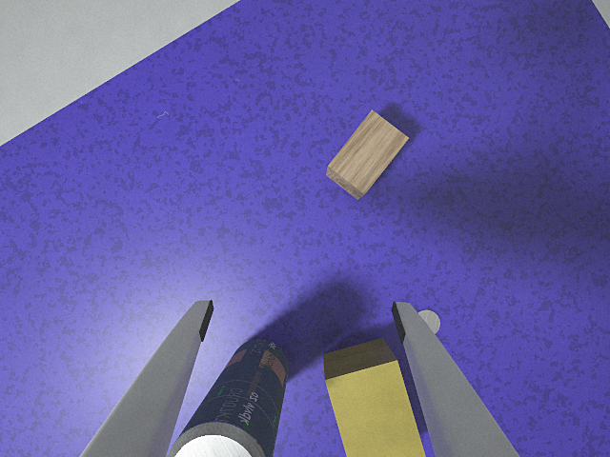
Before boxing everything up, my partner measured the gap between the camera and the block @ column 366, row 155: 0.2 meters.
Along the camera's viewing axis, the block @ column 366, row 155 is 0.2 meters out.
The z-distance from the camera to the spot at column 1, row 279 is 0.24 meters.
